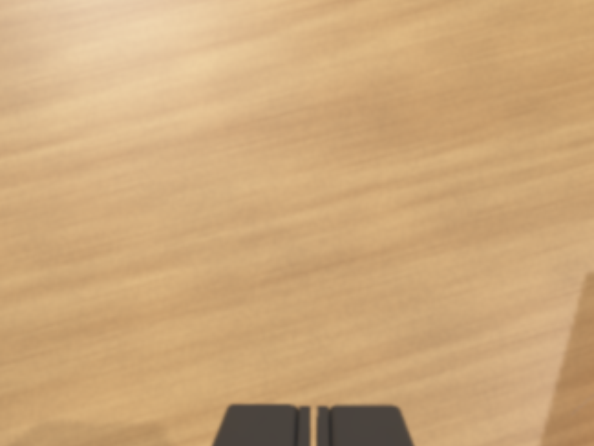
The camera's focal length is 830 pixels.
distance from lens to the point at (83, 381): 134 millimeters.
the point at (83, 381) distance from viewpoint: 134 millimeters
